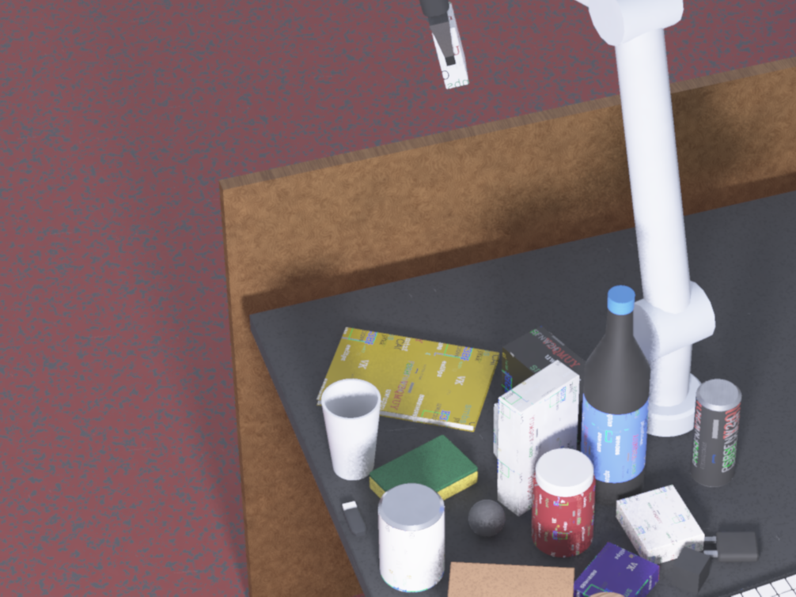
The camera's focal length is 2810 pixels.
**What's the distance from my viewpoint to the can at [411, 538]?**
Along the camera's viewing axis, the can at [411, 538] is 3.14 meters out.

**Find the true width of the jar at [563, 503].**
The physical width of the jar at [563, 503] comes out to 0.07 meters.

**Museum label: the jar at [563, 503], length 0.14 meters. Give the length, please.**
The true length of the jar at [563, 503], not its pixel size, is 0.14 meters.

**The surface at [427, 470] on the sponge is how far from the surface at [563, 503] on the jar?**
A string stretched from the surface at [563, 503] on the jar to the surface at [427, 470] on the sponge would measure 0.23 meters.

